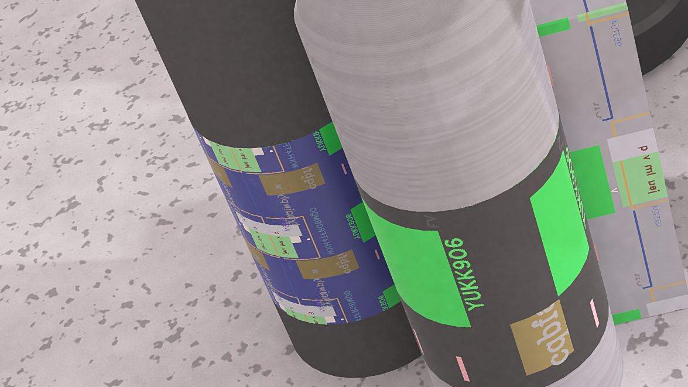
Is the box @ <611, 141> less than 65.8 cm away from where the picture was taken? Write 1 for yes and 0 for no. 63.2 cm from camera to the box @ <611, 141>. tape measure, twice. 1
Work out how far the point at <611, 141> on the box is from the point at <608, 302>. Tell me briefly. 8.9 cm
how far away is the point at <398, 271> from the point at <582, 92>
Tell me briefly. Straight line: 9.6 cm.
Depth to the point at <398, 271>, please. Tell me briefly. Depth: 61.9 cm.
